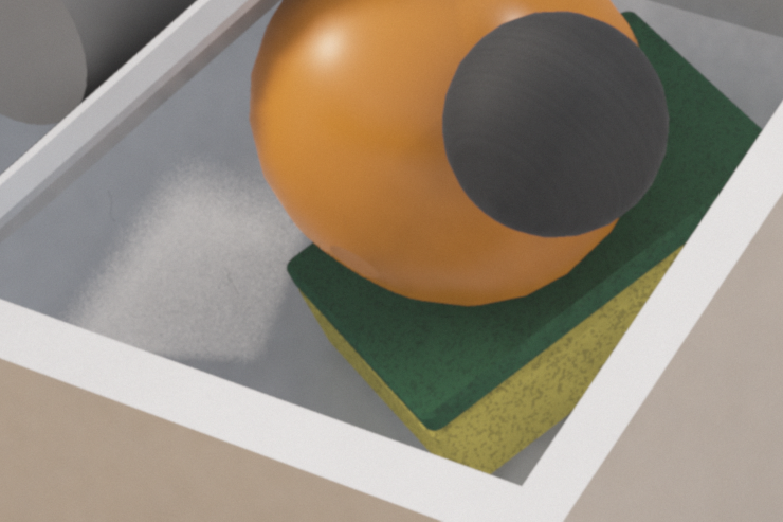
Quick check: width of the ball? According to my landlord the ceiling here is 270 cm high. ~4.2 cm
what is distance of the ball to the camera ~82.1 cm
